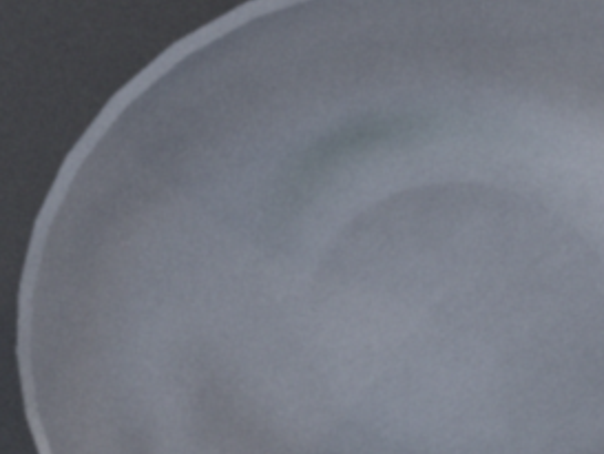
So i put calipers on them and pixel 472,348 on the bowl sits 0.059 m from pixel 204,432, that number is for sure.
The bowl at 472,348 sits 0.211 m from the camera.
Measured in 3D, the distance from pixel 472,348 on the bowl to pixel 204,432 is 0.059 m.
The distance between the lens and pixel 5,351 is 0.238 m.
